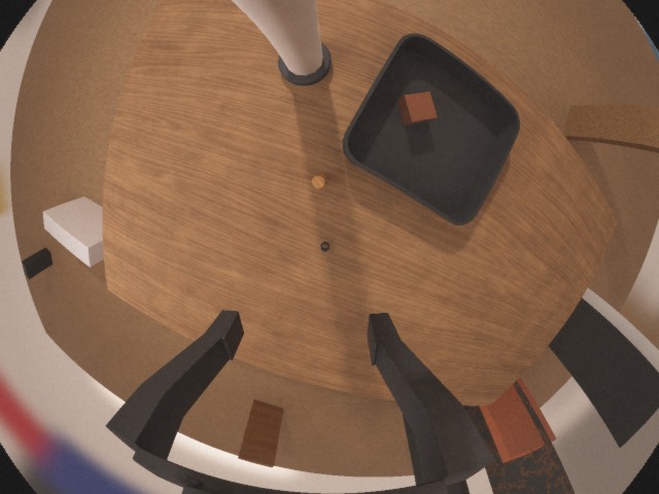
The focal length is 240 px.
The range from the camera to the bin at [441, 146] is 37 centimeters.
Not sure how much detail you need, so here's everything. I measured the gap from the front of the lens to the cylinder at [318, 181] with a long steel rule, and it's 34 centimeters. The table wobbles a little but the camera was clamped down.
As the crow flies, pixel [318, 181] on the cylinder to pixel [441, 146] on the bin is 23 centimeters.
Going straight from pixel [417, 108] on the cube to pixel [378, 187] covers 15 centimeters.
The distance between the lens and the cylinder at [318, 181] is 34 centimeters.
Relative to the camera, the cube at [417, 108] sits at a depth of 30 centimeters.
